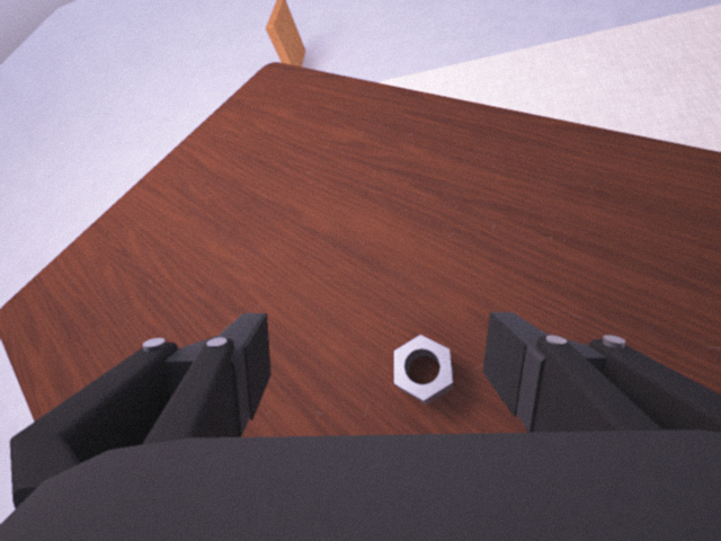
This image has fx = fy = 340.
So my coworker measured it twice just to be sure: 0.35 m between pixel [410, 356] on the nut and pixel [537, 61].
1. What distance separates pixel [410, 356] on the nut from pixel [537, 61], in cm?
35 cm
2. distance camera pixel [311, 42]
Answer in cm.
about 219 cm
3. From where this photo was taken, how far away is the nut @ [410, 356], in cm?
about 23.4 cm
